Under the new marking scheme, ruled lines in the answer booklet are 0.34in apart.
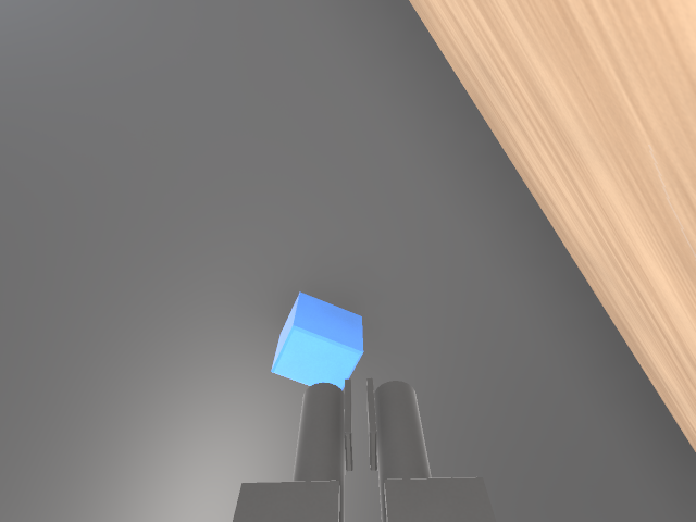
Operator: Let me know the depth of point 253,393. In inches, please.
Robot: about 10.7in
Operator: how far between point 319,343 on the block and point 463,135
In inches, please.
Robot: about 4.5in
